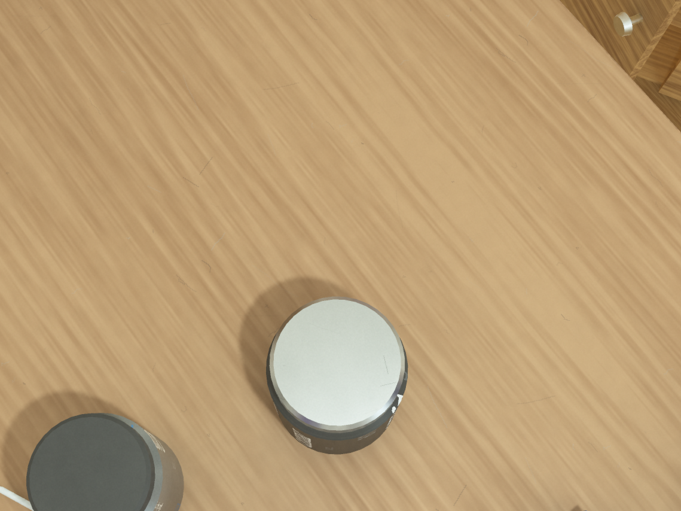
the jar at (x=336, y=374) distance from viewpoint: 481 mm
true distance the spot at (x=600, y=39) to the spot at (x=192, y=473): 923 mm
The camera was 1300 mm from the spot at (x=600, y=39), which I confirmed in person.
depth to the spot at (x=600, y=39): 1300 mm
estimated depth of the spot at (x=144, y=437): 494 mm
